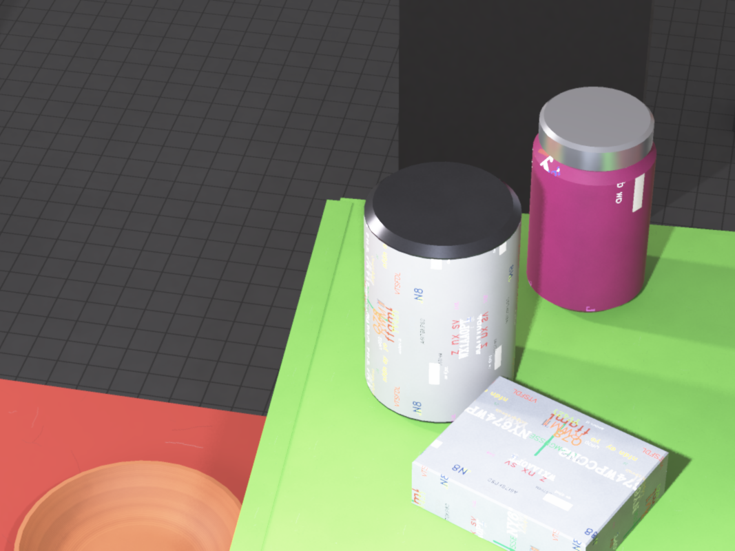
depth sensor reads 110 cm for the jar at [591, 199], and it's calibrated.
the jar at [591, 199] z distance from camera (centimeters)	110
